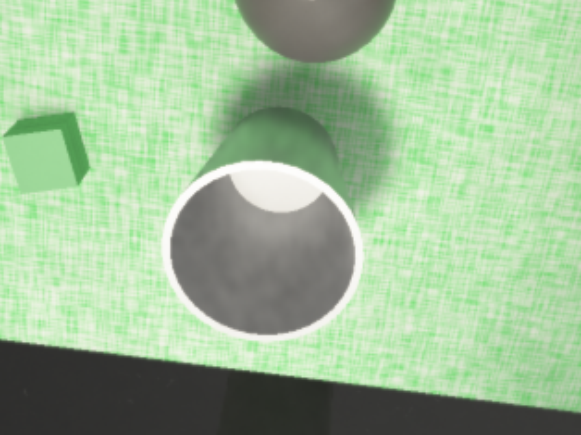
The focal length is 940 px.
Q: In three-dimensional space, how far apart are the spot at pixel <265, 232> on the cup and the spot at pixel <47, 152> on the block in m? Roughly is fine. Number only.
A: 0.1
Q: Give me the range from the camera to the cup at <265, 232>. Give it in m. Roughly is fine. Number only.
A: 0.44
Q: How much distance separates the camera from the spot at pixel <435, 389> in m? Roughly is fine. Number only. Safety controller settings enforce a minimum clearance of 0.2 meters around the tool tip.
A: 0.5
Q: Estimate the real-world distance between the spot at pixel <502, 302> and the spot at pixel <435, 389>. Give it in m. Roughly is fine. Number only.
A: 0.06
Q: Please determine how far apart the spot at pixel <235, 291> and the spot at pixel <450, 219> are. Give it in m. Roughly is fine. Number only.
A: 0.12
